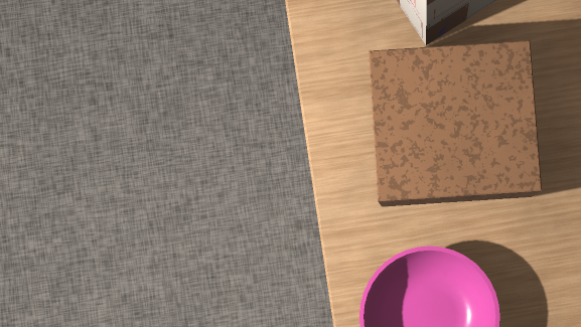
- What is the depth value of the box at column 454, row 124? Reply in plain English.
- 65.1 centimeters or so.
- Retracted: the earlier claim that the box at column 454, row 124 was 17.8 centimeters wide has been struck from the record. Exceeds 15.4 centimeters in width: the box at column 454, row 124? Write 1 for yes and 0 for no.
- 0
